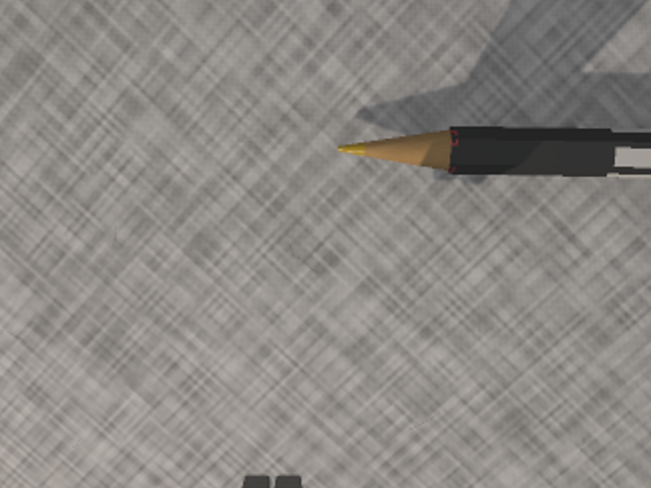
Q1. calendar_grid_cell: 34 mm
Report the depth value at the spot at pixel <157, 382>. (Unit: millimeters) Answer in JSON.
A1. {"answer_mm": 170}

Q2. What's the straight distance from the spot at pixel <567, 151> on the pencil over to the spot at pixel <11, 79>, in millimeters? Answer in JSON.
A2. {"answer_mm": 126}

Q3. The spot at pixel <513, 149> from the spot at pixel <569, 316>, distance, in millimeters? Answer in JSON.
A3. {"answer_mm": 44}

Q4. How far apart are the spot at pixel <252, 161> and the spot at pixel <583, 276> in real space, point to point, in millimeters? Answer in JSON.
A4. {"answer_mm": 82}

